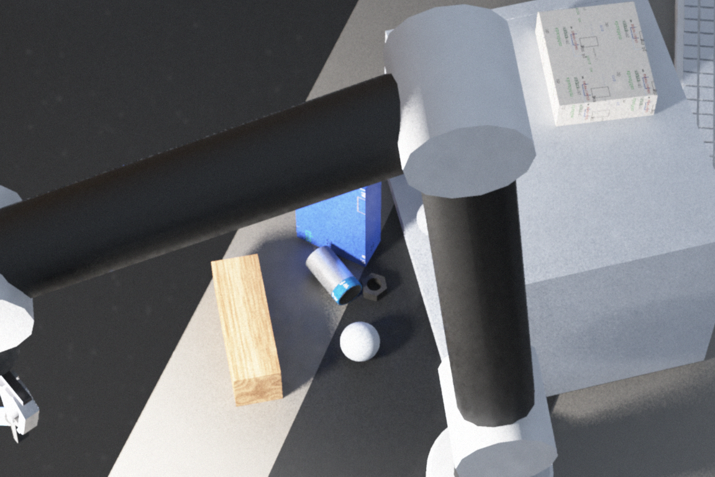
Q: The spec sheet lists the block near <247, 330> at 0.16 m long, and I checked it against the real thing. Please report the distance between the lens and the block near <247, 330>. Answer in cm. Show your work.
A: Physical size ≈ 16.0 cm (from the question)
Endpoints: (234, 258), (260, 401)
Size in pixels = √((260 − 234)² + (401 − 258)²) = 145 px
Focal length ≈ 2160 px
Distance = focal length × physical size / size in pixels = 2160 × 16.0 / 145 = 238.3 cm
